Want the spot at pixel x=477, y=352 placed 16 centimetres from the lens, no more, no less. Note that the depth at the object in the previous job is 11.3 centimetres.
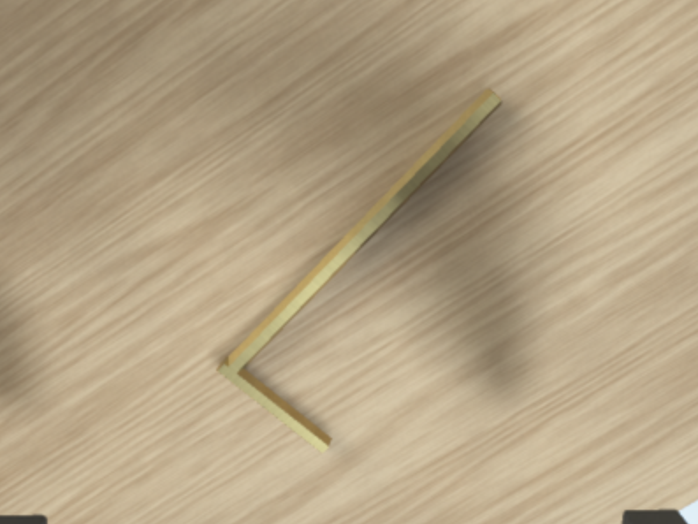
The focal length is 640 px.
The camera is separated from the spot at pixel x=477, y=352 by 14.8 centimetres.
